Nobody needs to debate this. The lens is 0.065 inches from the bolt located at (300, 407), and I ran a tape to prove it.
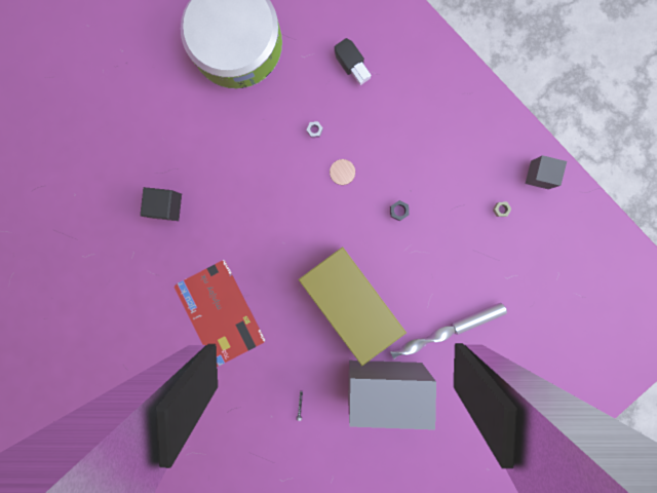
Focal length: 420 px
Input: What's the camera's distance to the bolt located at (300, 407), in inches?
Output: 0.065 inches can't be right. It looks like about 15 inches.
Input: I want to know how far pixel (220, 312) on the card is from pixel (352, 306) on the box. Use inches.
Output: 5 inches
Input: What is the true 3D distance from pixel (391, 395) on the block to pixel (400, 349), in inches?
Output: 2 inches
